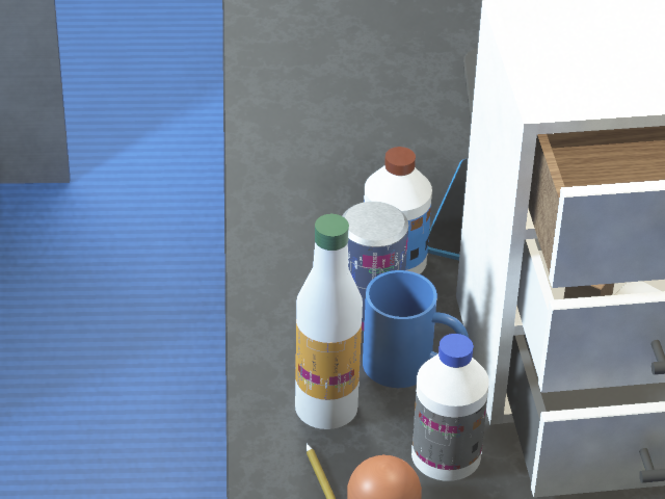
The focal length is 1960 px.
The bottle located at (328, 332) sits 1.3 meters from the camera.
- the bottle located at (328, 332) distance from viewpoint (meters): 1.3
